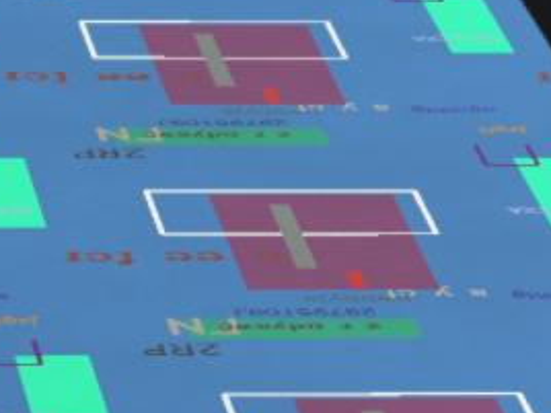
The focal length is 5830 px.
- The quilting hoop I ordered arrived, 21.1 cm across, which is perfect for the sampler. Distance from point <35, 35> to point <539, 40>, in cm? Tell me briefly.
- Looks like 5.5 cm.
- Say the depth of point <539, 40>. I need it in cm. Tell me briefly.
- I'd estimate 63.1 cm.
